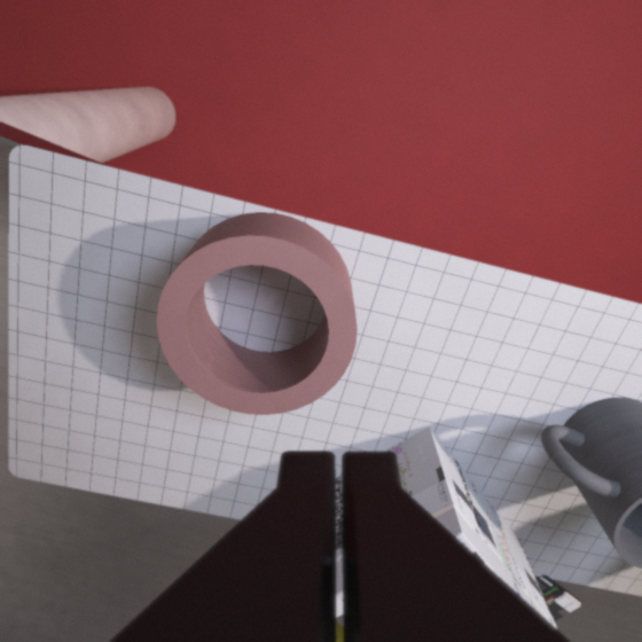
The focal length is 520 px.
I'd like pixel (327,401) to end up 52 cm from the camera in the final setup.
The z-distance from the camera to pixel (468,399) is 35 cm.
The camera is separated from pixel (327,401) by 35.1 cm.
